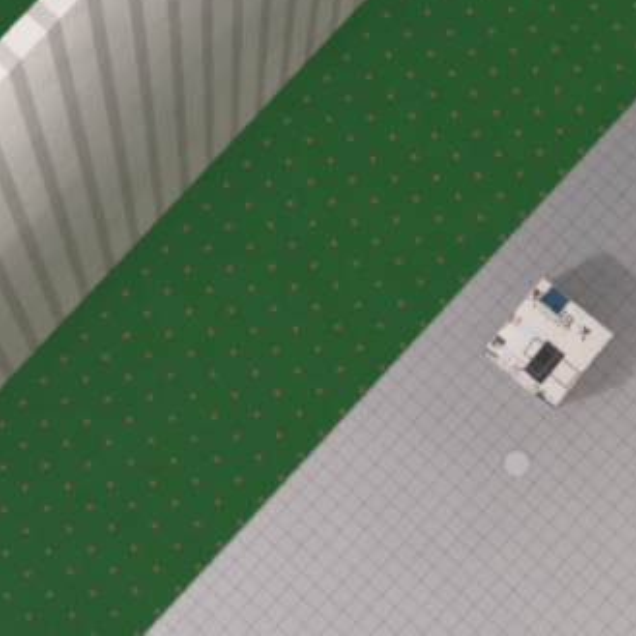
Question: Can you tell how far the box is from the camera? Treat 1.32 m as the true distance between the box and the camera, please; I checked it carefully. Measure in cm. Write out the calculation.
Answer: Distance ≈ 132.0 cm (given)
Answer: 132.0 cm
